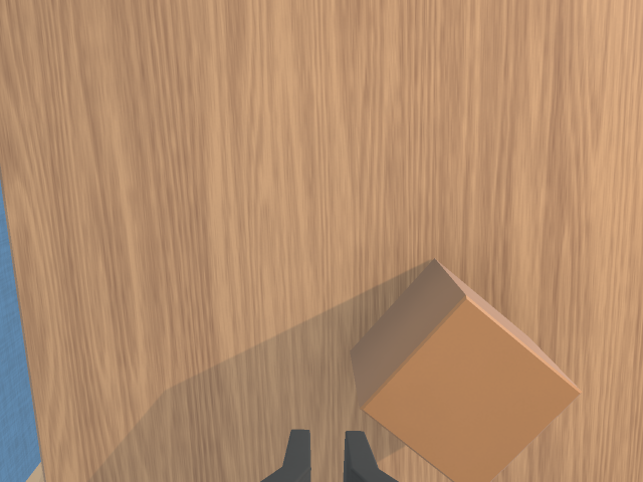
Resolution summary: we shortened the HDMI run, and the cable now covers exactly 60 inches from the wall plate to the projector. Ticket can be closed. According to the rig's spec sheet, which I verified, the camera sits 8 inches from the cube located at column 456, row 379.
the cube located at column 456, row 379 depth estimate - 8 inches
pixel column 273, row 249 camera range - 10 inches
